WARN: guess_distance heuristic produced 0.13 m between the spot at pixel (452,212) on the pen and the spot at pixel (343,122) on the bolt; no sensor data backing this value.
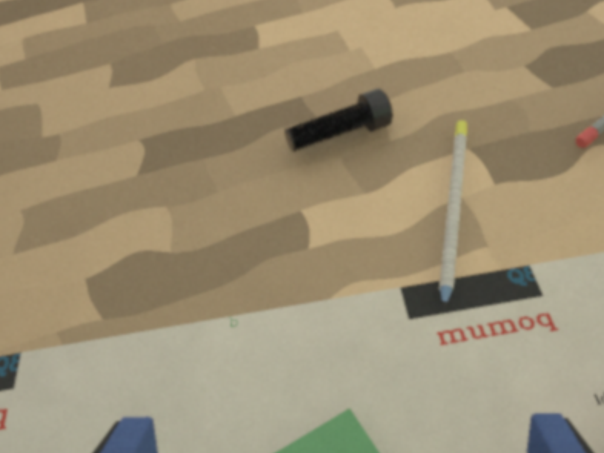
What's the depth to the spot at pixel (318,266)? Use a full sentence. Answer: The depth at the spot at pixel (318,266) is 0.323 m.
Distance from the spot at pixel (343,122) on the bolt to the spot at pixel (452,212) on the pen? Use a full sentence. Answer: The spot at pixel (452,212) on the pen and the spot at pixel (343,122) on the bolt are 0.096 m apart.
